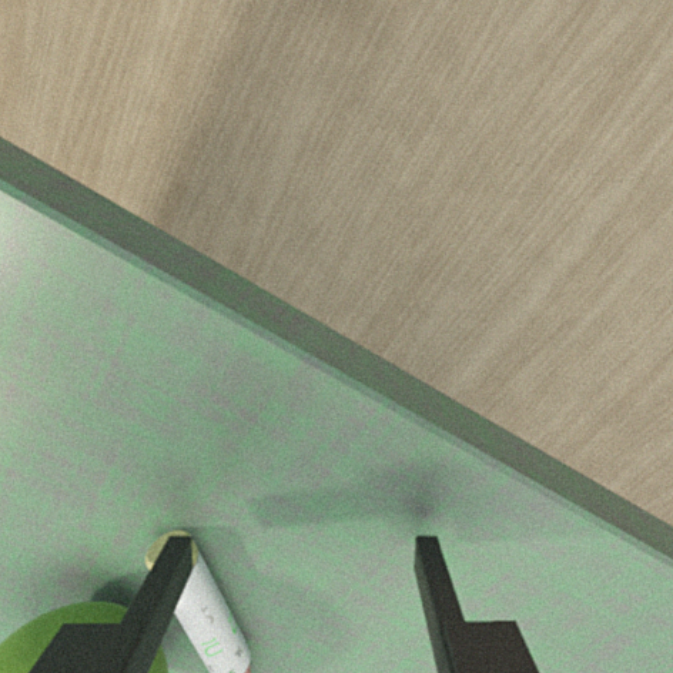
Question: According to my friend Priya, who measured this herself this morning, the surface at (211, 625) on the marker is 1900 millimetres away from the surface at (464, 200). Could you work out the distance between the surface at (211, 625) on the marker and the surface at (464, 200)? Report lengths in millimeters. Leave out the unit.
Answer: 1900

